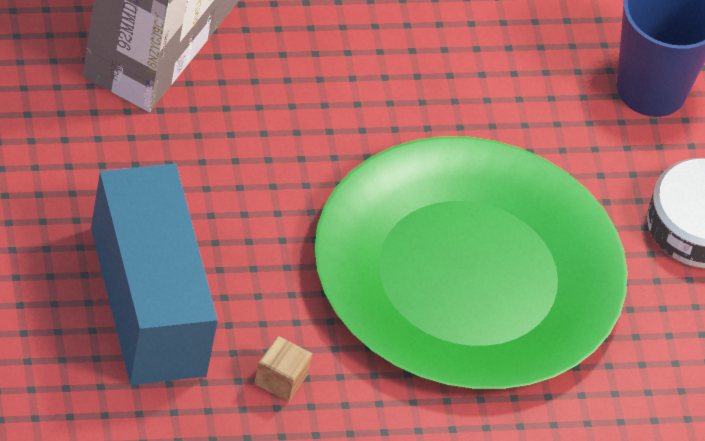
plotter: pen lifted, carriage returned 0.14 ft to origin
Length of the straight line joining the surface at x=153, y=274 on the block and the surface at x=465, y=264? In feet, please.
About 0.9 ft

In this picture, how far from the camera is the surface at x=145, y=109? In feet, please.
About 13.4 ft

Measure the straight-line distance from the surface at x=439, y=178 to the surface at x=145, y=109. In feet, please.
About 0.8 ft

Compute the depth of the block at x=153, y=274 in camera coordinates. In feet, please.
About 12.8 ft

